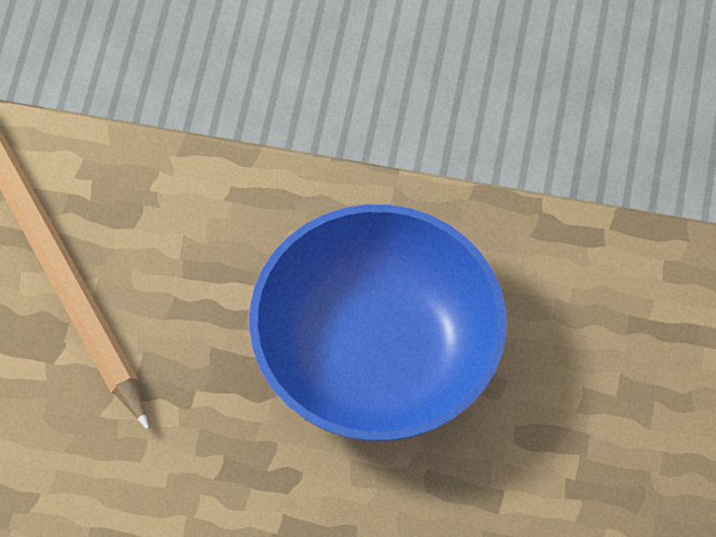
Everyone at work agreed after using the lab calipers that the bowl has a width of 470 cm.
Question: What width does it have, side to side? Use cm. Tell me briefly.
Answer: I think there's been a mix-up: it looks like 8.9 cm, not 470 cm.

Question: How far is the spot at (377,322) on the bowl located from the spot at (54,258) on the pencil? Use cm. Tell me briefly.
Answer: Estimated: 11.8 cm.

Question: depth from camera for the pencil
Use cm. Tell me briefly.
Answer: The camera is 80.6 cm from the pencil.

